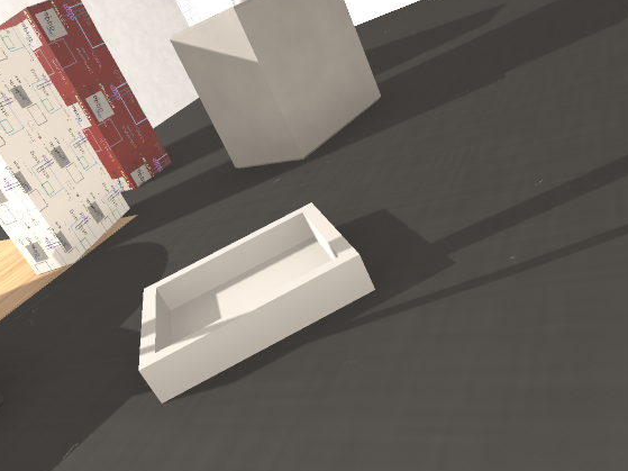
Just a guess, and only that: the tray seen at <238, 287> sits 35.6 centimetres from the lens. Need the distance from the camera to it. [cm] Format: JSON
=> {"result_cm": 28.5}
